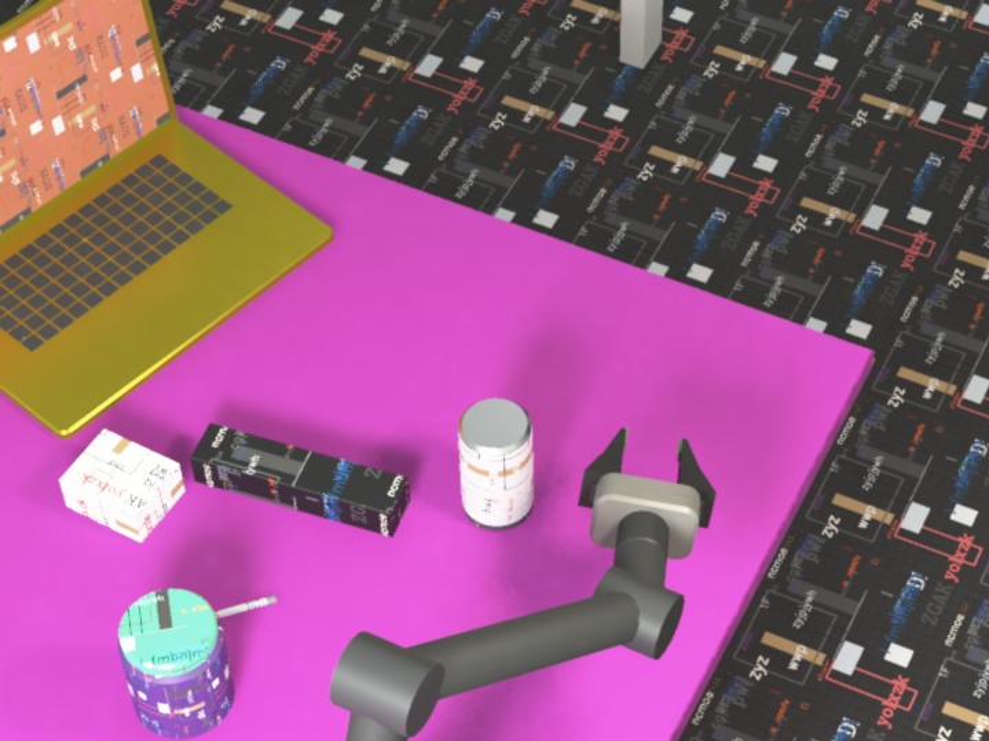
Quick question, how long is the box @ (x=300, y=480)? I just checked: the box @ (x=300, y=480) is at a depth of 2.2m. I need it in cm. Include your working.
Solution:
Distance = 220.0 cm (your figure)
Edge pixels: (194, 449), (405, 509)
Size in pixels = √((405 − 194)² + (509 − 449)²) = 219 px
Focal length ≈ 2350 px
True size = distance × size in pixels ÷ focal length = 220.0 × 219 ÷ 2350 = 20.5 cm
